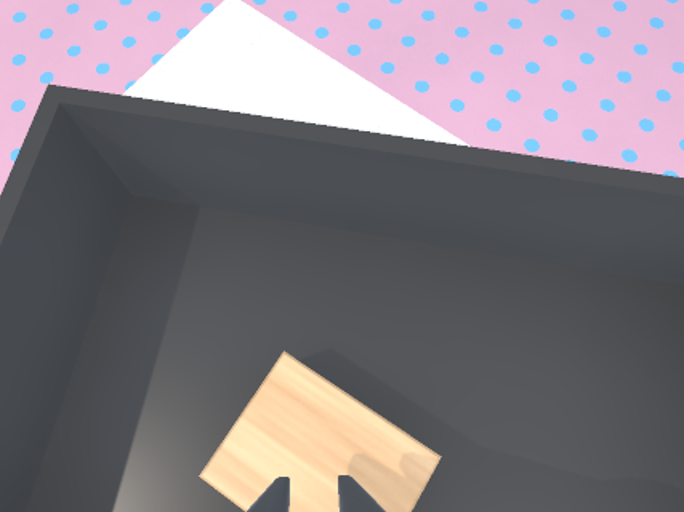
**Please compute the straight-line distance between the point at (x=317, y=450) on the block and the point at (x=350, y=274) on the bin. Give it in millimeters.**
59

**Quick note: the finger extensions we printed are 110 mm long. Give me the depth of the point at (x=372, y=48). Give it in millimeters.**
216

